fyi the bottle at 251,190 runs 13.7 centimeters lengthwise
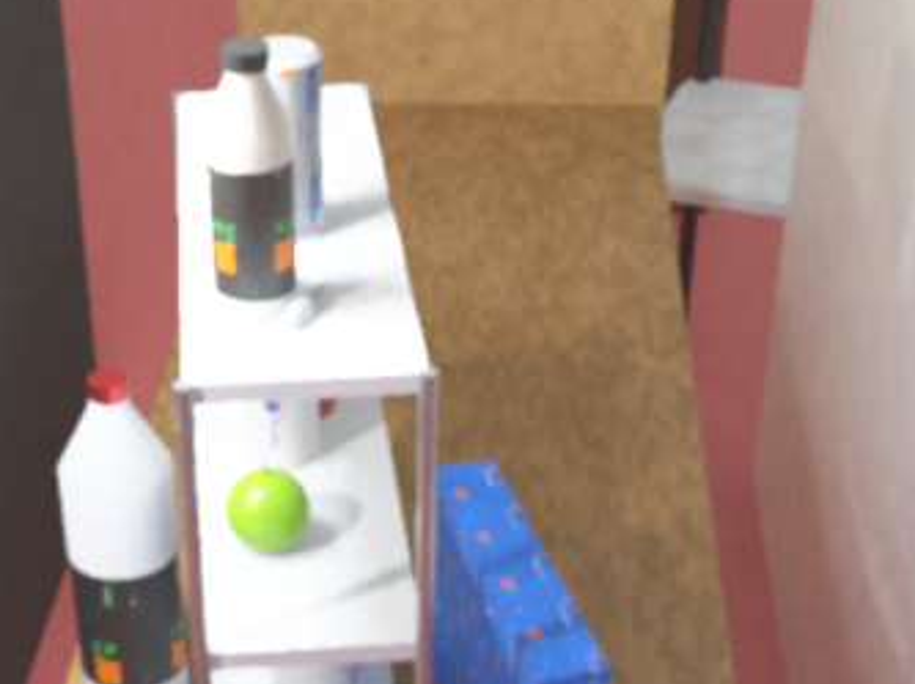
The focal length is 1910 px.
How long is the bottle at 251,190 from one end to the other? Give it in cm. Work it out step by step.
Actual span ~ 13.7 cm (your figure)
No estimate is needed, so the answer is 13.7 cm.
